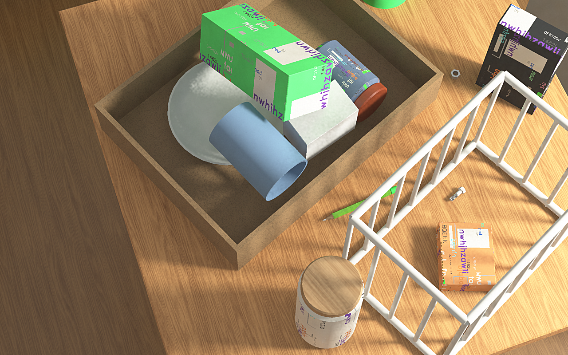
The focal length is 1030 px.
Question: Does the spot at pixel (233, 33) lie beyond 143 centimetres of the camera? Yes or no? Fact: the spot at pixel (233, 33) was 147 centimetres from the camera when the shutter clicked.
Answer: Yes.

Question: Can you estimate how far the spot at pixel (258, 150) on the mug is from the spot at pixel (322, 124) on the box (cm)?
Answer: 11 centimetres.

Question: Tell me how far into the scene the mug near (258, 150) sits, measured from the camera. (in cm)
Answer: 142 centimetres.

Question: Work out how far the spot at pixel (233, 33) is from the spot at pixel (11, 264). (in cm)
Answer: 96 centimetres.

